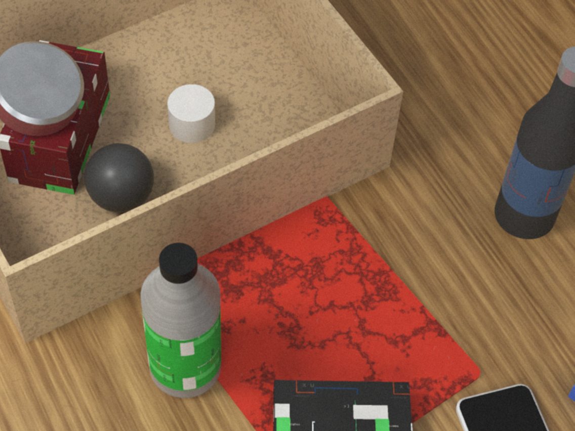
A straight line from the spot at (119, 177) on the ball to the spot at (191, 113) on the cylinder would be 11.7 centimetres long.
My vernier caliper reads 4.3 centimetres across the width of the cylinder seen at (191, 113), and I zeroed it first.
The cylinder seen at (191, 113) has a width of 4.3 centimetres.
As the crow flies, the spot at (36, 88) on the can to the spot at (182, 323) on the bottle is 27.1 centimetres.
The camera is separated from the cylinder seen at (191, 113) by 115.5 centimetres.
